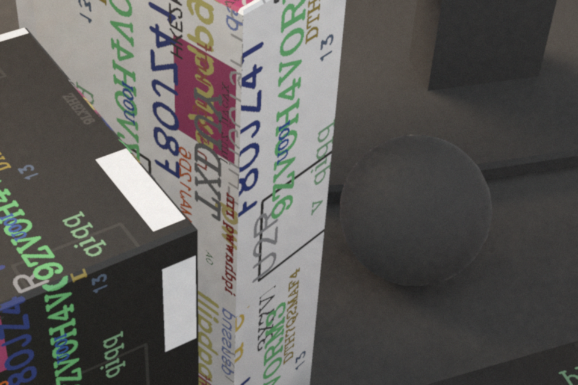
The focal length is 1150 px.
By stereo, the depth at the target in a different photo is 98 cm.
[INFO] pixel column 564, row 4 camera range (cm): 58
